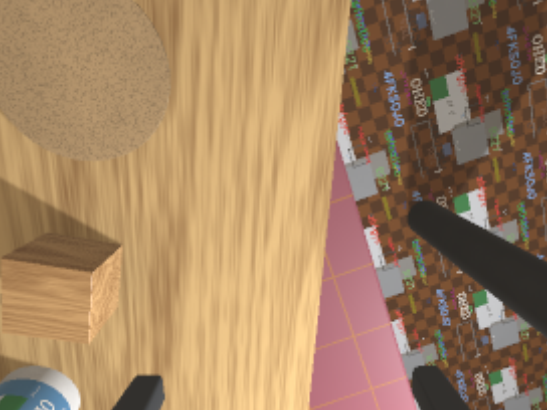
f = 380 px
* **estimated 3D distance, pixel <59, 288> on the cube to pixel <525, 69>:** 103.3 centimetres
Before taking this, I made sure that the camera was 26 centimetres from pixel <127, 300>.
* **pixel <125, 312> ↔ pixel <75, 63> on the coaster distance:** 15.4 centimetres
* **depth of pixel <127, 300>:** 26 centimetres
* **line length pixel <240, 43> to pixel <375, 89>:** 66 centimetres
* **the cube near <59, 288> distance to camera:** 20.9 centimetres
